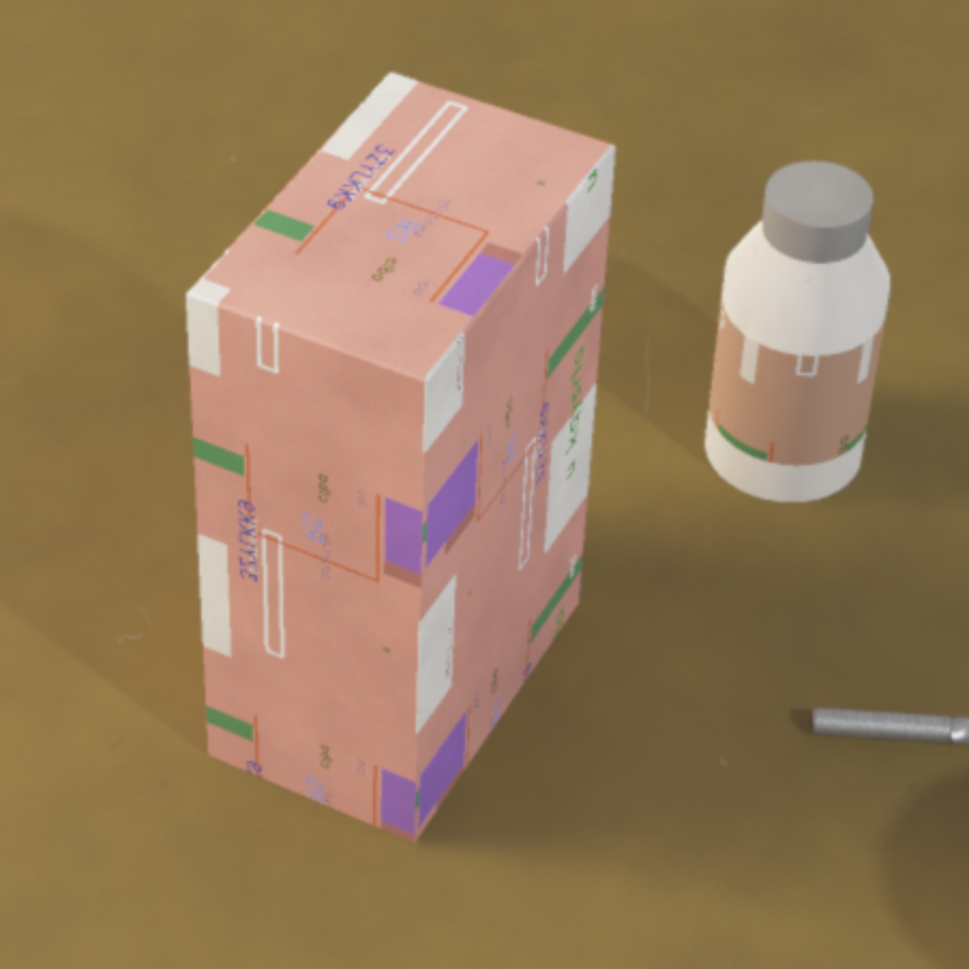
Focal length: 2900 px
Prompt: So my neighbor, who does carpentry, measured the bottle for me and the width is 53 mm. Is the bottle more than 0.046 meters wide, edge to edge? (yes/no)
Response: yes

